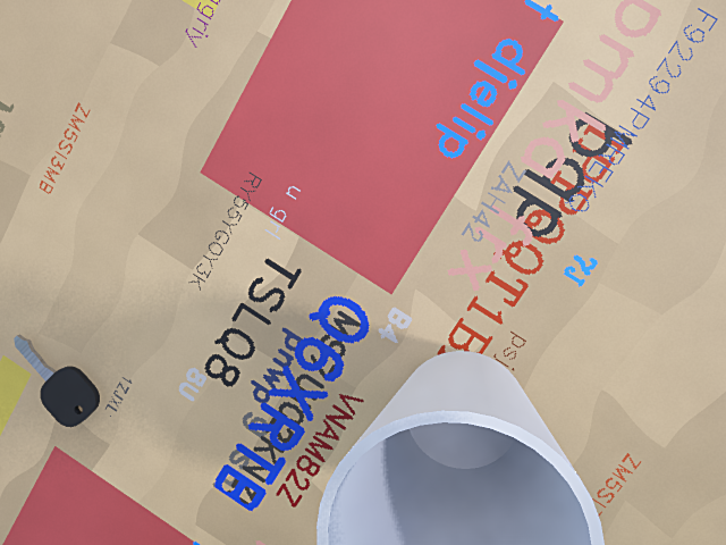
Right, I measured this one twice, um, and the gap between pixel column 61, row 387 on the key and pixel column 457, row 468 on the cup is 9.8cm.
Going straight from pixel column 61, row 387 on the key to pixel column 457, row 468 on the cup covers 9.8cm.
